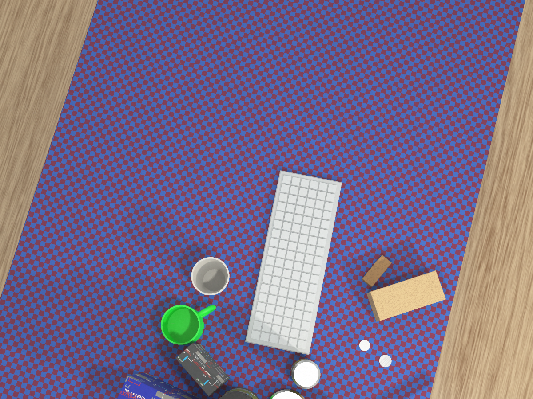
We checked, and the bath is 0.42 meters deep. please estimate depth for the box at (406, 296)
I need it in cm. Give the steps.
Physical span ~ 14.2 cm
Endpoints: (371, 307), (440, 284)
Span in the image = sqrt((440 - 371)**2 + (307 - 284)**2) = 73 px
Focal length ~ 860 px
Depth = focal length * physical span / span in the image = 860 * 14.2 / 73 = 167.3 cm
